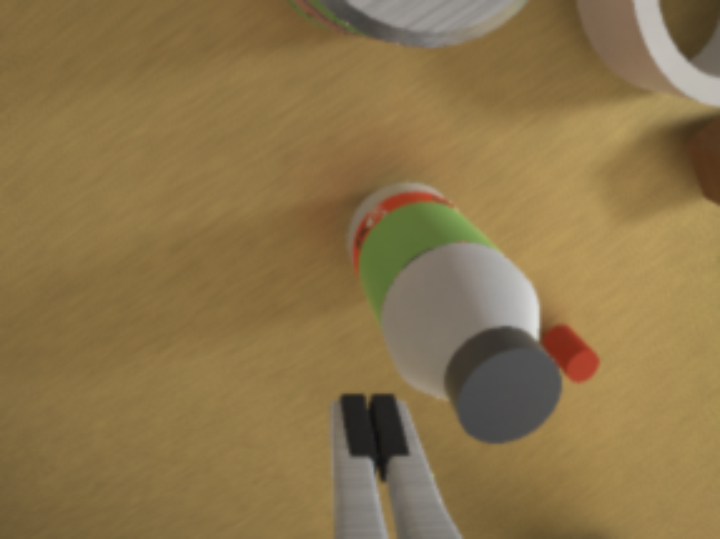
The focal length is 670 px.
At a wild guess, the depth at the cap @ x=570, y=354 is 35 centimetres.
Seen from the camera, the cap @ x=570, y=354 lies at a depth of 30 centimetres.
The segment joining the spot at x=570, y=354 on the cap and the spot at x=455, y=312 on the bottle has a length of 14 centimetres.
